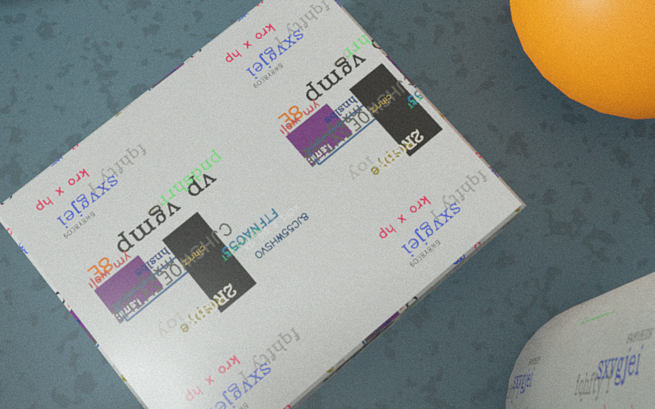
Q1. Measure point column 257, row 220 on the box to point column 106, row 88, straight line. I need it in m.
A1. 0.065

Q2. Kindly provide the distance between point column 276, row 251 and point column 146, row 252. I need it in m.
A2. 0.028

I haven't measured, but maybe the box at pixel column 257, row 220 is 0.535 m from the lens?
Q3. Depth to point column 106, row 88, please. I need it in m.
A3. 0.225

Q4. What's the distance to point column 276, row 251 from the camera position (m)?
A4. 0.187

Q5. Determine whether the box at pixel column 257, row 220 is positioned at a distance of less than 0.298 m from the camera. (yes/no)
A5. yes

